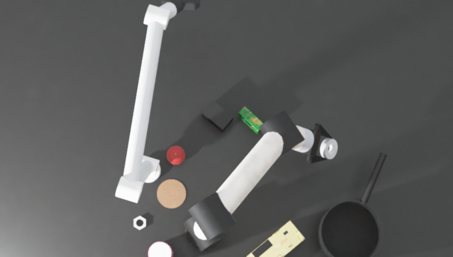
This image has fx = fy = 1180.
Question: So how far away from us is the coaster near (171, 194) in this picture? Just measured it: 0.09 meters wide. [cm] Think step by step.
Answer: Real size = 9.0 cm (from the question)
Edge pixels: (157, 193), (185, 193)
Size in pixels = 185 - 157 = 28 px
Distance = focal length × real size / size in pixels = 1180 × 9.0 / 28 = 379.3 cm
